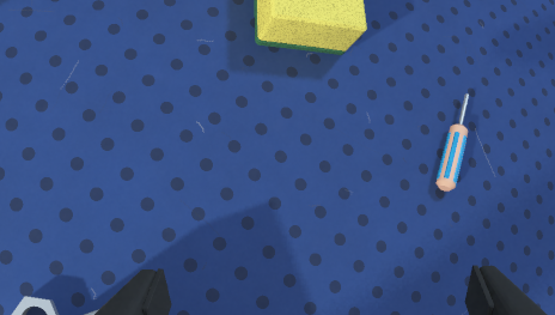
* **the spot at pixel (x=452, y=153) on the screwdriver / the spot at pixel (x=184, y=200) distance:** 19.8 centimetres.
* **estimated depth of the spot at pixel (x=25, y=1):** 30.3 centimetres.
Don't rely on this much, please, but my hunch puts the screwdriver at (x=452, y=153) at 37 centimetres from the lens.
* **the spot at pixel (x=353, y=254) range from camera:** 32.6 centimetres.
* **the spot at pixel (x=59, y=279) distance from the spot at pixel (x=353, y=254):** 18.8 centimetres.
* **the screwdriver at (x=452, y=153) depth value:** 35.7 centimetres.
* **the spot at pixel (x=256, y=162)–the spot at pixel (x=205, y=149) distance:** 3.4 centimetres.
